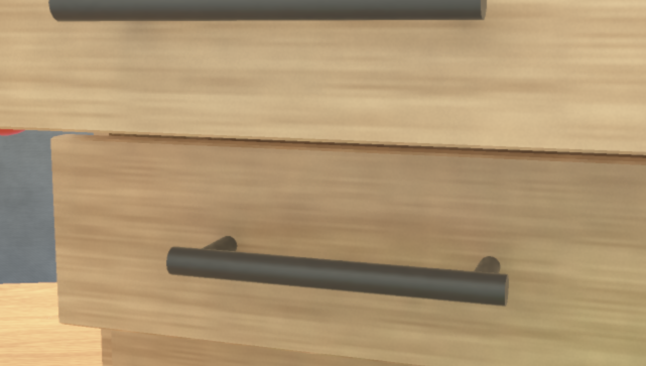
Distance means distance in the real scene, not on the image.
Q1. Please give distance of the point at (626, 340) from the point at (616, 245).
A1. I'd say 3.5 cm.

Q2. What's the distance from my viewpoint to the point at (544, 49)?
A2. It's roughly 26.5 cm from the lens.

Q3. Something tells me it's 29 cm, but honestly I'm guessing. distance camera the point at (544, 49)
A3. About 26.5 cm.

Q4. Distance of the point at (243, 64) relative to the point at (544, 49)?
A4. Just about 9.3 cm.

